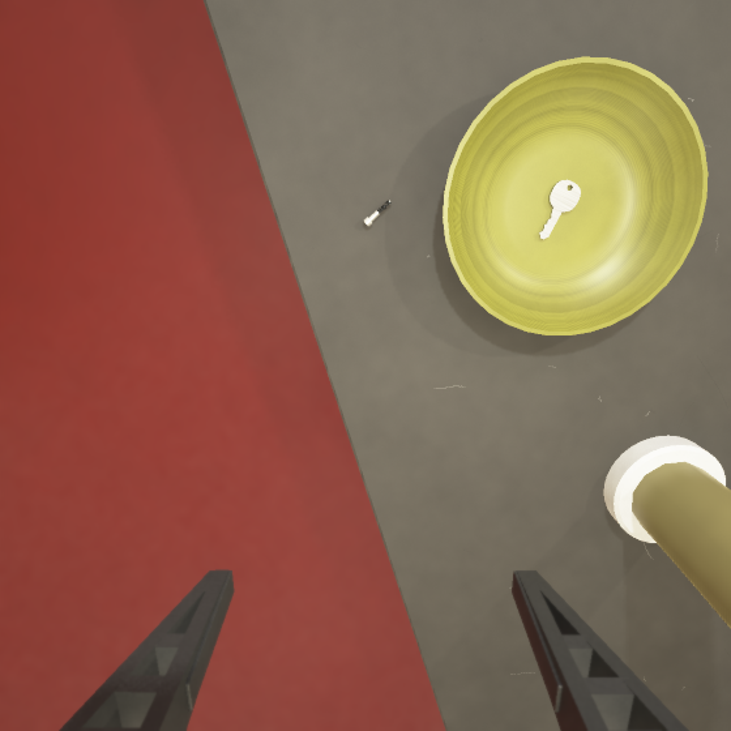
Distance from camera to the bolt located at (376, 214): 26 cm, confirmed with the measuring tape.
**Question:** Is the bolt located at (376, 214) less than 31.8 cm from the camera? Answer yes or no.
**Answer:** yes

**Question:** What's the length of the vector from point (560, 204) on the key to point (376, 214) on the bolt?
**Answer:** It comes to 9.4 cm.

